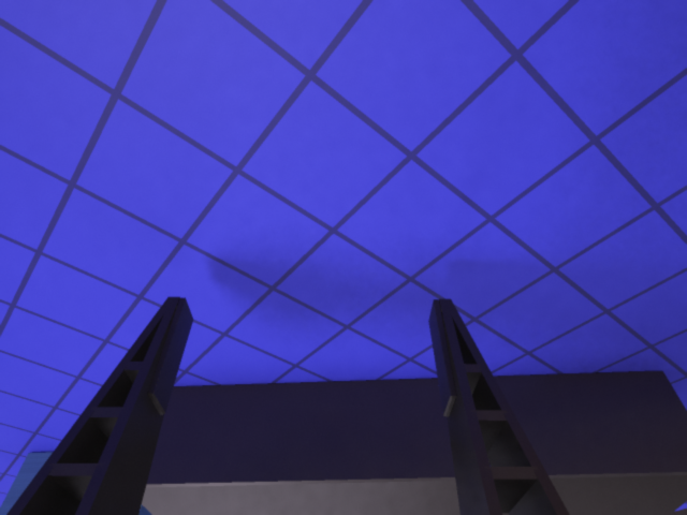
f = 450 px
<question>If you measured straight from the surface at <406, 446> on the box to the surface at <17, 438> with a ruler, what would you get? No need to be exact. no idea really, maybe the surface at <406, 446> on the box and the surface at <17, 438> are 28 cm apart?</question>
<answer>21 cm</answer>
